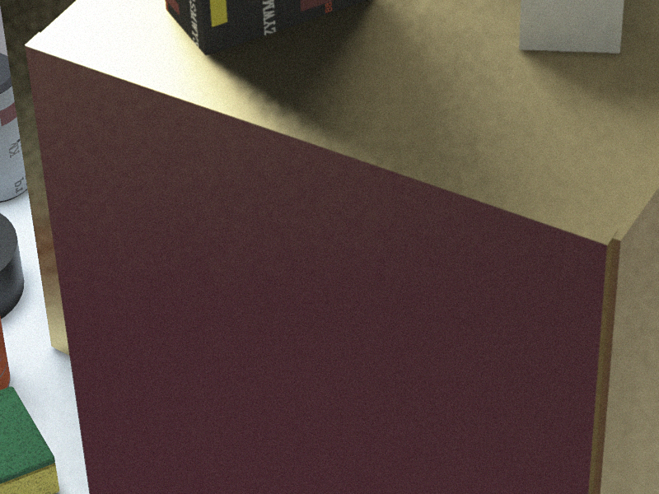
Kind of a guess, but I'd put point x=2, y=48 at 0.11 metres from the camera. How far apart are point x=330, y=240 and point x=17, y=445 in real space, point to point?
roughly 0.744 metres

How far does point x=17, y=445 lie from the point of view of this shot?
roughly 1.683 metres

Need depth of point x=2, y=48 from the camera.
roughly 2.433 metres

